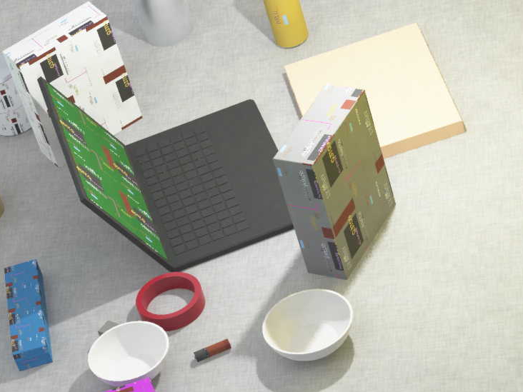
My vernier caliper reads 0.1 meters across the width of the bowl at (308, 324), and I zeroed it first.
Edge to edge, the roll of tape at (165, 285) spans 0.08 meters.
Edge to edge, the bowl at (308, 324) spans 0.1 meters.
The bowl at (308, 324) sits 2.71 meters from the camera.
